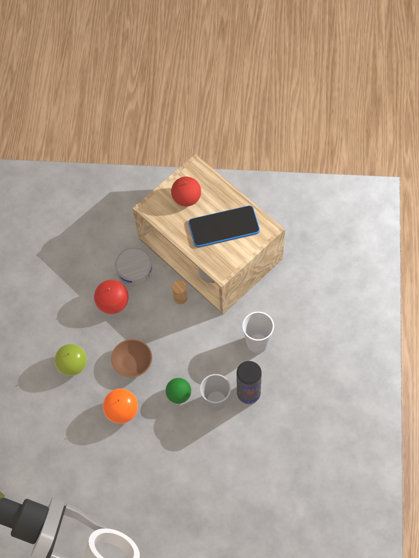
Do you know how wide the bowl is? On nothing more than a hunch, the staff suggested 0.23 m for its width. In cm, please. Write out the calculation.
Distance from the camera ≈ 236.9 cm
Opposite edges: (111, 358), (151, 358)
Size in pixels = 151 − 111 = 40 px
Focal length ≈ 1060 px
Physical size = distance from the camera × size in pixels / focal length = 236.9 × 40 / 1060 = 8.9 cm
